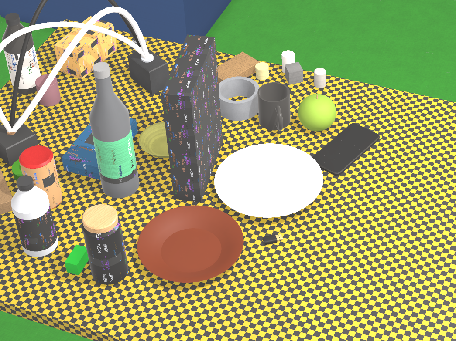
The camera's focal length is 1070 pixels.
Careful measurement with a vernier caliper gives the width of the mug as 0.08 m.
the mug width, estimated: 0.08 m
